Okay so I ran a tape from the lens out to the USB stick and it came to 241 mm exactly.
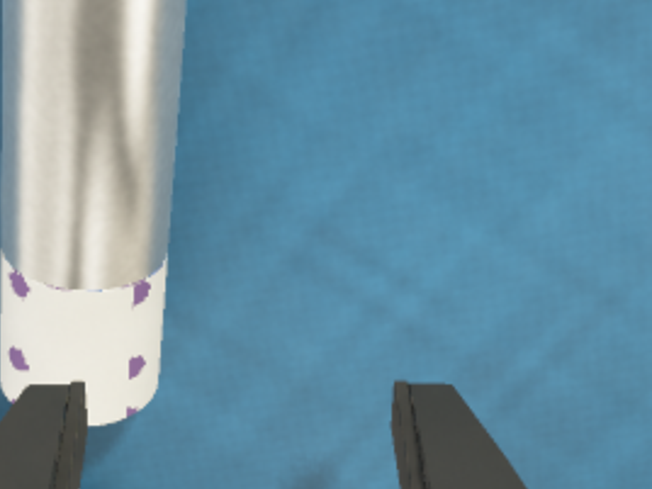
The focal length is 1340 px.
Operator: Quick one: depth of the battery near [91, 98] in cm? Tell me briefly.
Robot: It's about 10 cm away.
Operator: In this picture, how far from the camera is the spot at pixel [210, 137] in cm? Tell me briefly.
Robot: Estimated at 11.8 cm.
